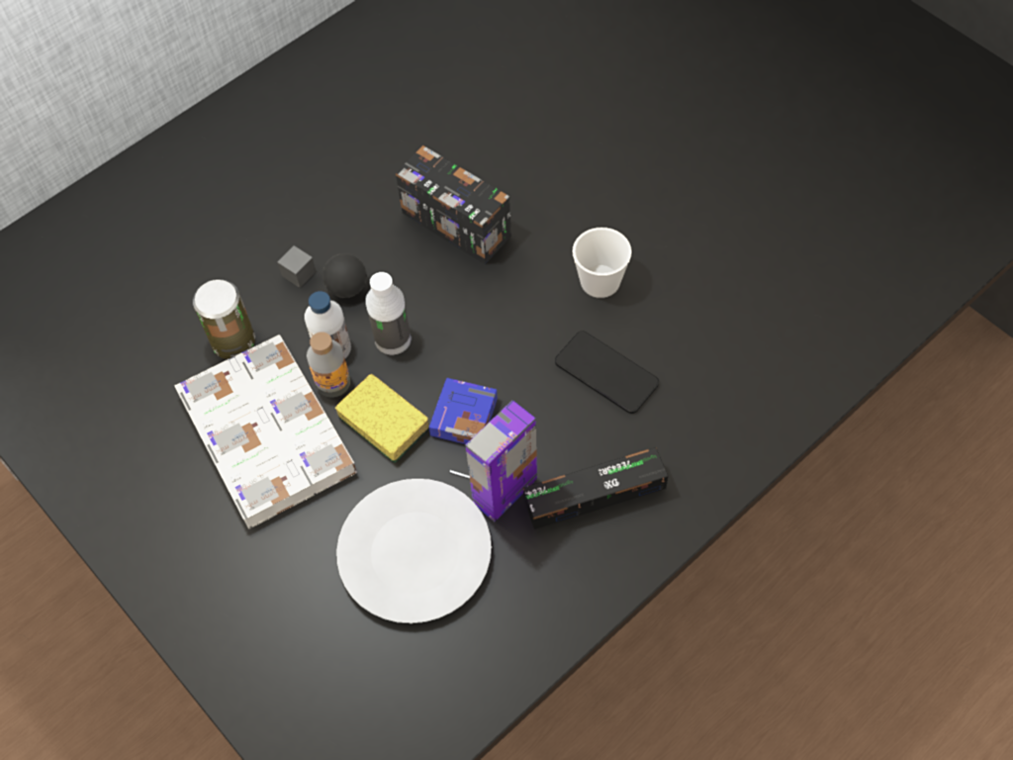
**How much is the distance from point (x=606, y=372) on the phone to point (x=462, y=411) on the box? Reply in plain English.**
About 0.22 m.

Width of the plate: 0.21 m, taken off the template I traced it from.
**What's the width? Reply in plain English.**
It's 0.21 m.

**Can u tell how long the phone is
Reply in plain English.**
0.15 m end to end.

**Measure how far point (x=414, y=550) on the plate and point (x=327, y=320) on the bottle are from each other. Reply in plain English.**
I get 0.36 m.

